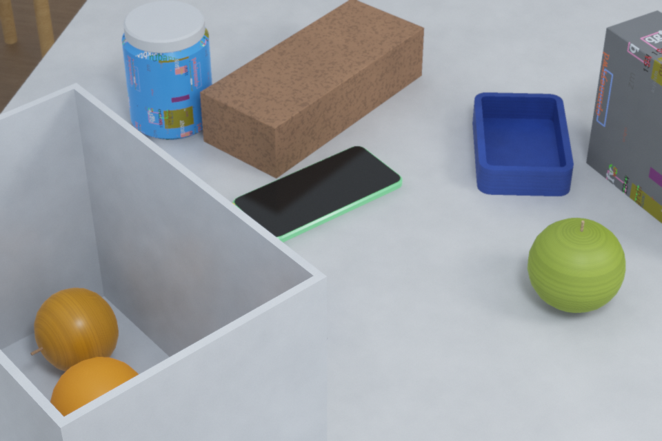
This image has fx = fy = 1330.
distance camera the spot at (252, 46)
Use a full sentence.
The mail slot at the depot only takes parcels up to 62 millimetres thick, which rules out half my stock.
The camera sees the spot at (252, 46) at a depth of 1495 millimetres.
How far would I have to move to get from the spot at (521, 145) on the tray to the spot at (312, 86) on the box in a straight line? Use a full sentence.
Measured in 3D, the distance from the spot at (521, 145) on the tray to the spot at (312, 86) on the box is 220 millimetres.
